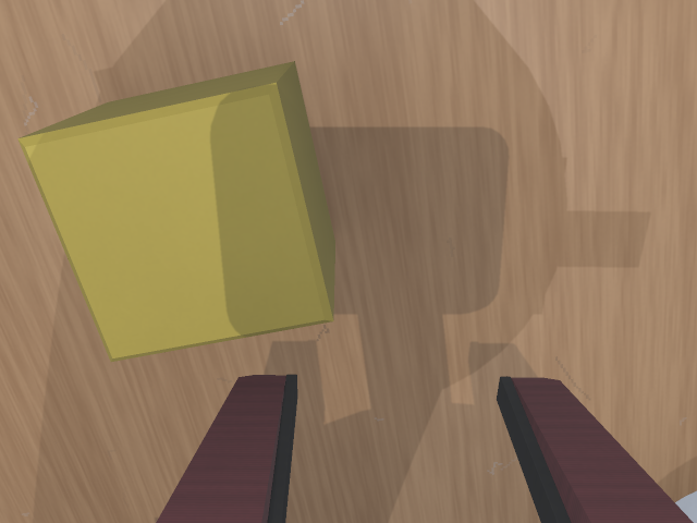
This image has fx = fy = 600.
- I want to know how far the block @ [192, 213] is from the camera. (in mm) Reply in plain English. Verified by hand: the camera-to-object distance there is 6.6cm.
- The distance between the lens and the block @ [192, 213] is 66 mm.
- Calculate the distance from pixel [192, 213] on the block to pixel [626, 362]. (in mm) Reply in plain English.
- Measured point to point, pixel [192, 213] on the block and pixel [626, 362] are 82 mm apart.
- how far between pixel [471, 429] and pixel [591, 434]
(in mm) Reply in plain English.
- The 3D distance between pixel [471, 429] and pixel [591, 434] comes to 50 mm.
